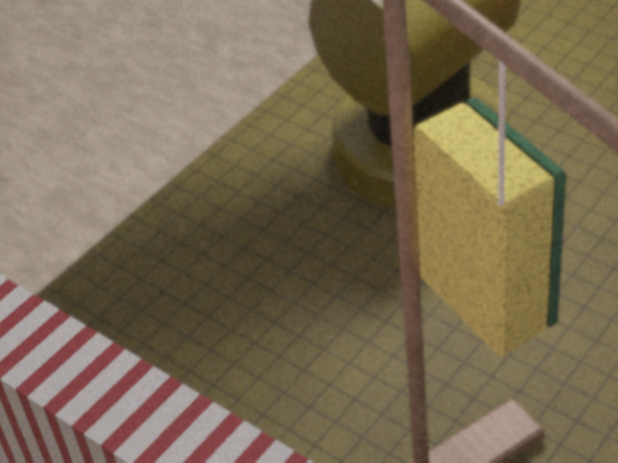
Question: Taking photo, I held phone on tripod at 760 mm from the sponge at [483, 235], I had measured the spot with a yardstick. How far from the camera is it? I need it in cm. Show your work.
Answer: Distance from the camera = 76.0 cm (as stated)
No estimate is needed, so the answer is 76.0 cm.
